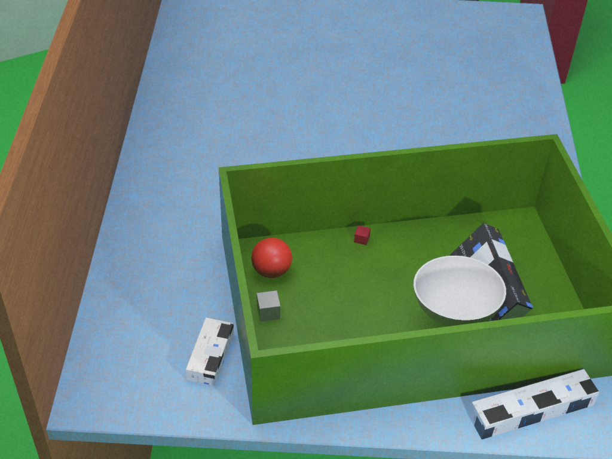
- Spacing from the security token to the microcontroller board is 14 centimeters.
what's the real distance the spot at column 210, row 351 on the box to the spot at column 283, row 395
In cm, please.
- I'd say 16 centimeters.
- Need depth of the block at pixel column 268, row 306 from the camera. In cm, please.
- 159 centimeters.
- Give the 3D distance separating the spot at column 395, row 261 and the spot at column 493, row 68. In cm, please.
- 63 centimeters or so.
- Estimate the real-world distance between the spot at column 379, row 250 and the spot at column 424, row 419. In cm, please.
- Approximately 35 centimeters.
